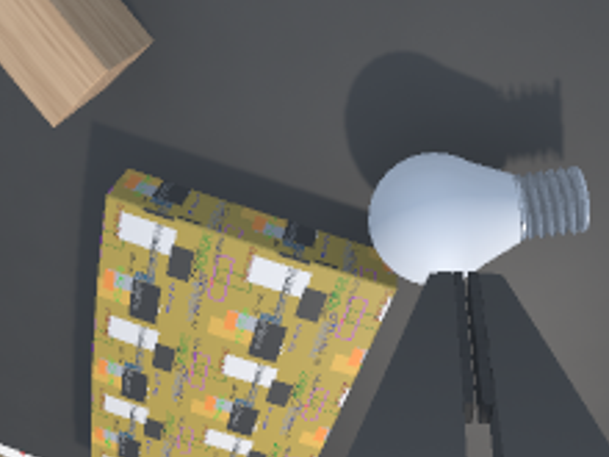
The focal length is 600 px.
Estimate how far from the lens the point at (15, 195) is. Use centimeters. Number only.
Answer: 27
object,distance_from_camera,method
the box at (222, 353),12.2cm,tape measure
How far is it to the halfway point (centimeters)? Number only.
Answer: 6.1
